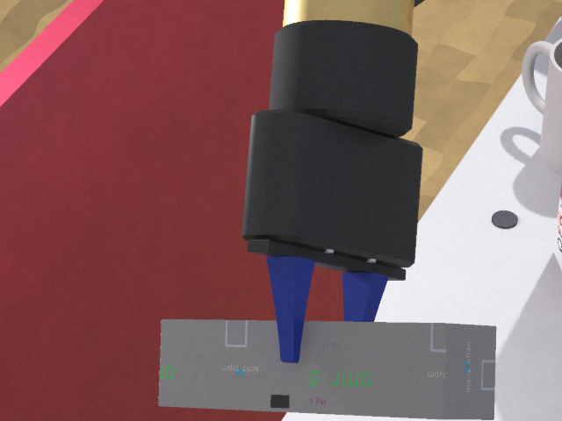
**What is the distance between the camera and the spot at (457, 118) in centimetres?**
Approx. 330.4 centimetres

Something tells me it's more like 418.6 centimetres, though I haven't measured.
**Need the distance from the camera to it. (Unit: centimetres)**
Approx. 330.4 centimetres

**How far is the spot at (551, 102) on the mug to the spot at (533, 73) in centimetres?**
Approx. 6.3 centimetres

